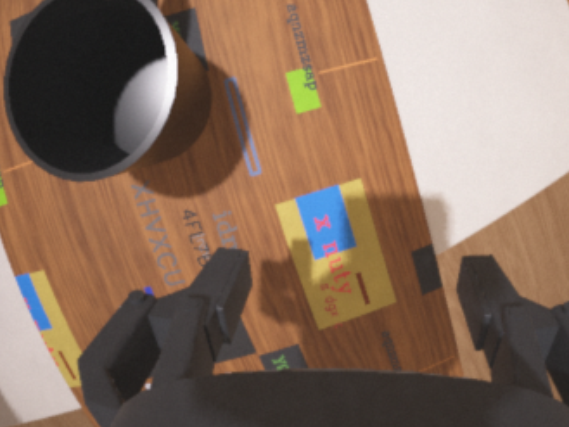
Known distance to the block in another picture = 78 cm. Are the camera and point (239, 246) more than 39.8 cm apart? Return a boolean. false
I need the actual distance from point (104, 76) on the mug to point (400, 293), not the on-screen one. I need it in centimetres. 23.8 cm
